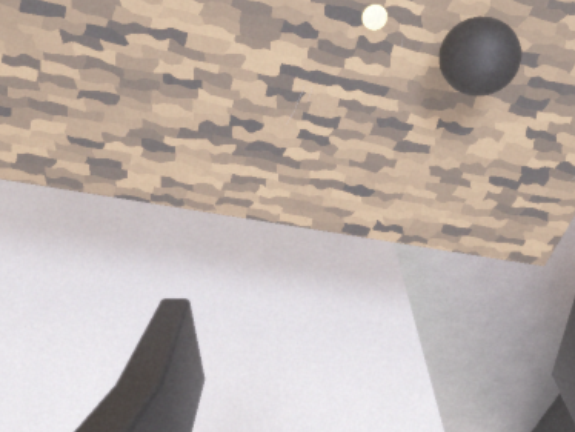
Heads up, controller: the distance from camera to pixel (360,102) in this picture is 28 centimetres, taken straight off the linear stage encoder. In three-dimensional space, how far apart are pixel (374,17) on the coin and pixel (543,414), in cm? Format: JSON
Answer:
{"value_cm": 137.9}
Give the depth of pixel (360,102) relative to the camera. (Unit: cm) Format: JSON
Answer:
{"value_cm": 28}
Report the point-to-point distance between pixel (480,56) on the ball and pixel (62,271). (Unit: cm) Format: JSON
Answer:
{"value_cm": 52}
